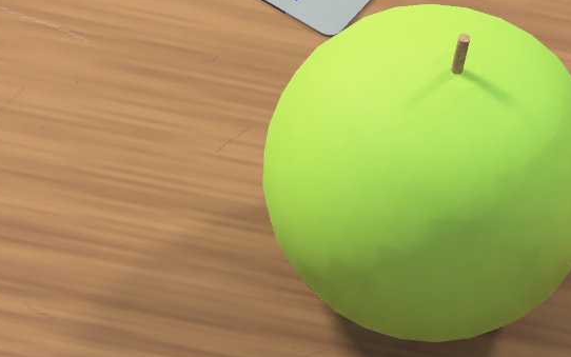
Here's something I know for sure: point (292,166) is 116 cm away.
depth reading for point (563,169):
116 cm
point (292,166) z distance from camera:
116 cm
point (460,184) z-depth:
114 cm
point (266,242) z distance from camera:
122 cm
